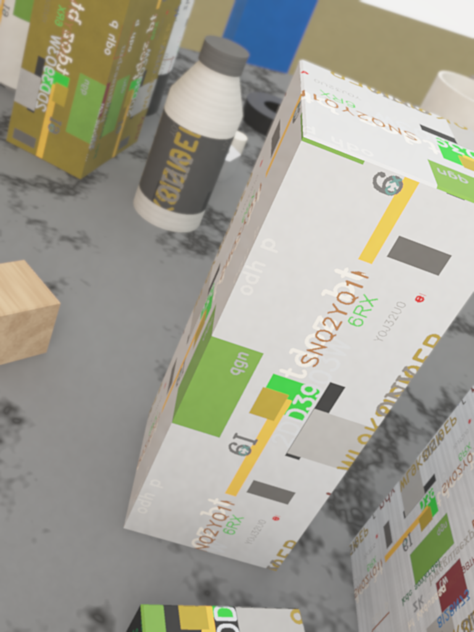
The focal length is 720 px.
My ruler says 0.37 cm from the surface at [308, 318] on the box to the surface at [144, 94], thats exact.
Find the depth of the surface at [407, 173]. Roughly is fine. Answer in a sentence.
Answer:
The camera is 0.21 m from the surface at [407, 173].
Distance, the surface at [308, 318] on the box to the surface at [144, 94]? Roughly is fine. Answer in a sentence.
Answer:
About 0.37 m, going by the photo. Is 0.37 cm a typo?
